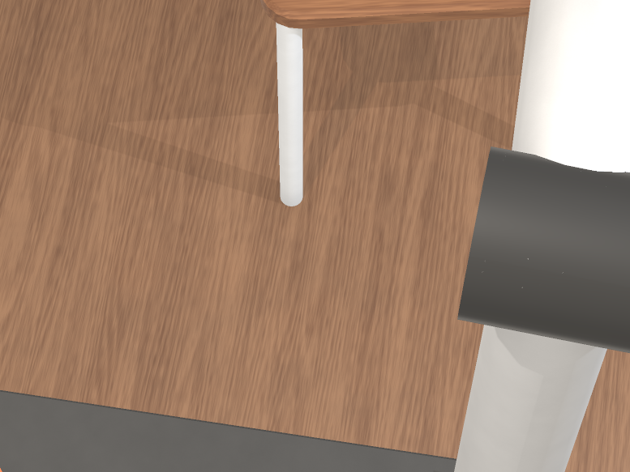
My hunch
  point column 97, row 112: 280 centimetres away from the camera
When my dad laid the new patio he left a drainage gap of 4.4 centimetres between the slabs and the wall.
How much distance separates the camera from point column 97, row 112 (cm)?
261.7 cm
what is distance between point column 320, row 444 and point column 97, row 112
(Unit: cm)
102.9 cm
